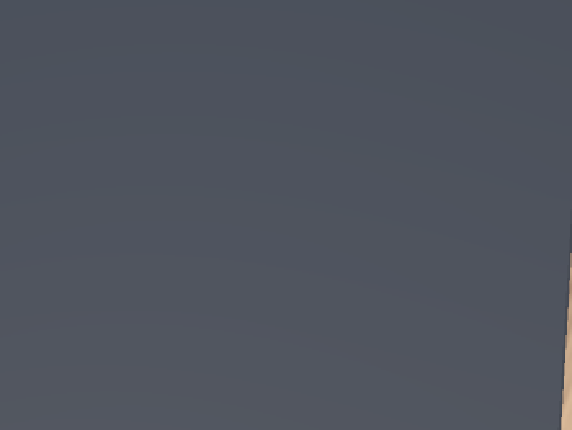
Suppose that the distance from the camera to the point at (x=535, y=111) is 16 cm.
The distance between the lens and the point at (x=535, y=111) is 16 cm.
